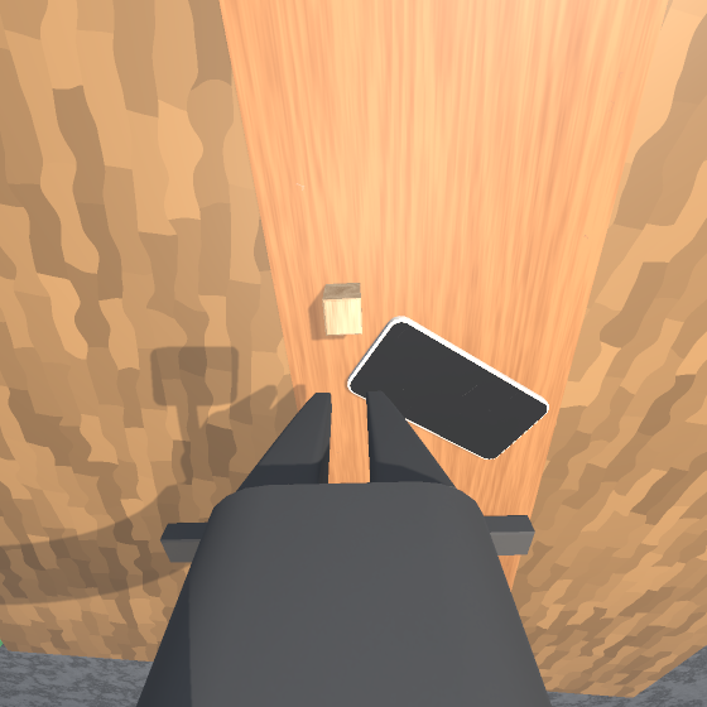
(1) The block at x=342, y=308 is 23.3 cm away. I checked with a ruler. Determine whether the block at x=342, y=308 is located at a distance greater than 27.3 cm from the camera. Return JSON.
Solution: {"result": false}
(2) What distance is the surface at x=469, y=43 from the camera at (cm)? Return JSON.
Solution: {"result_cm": 19.2}
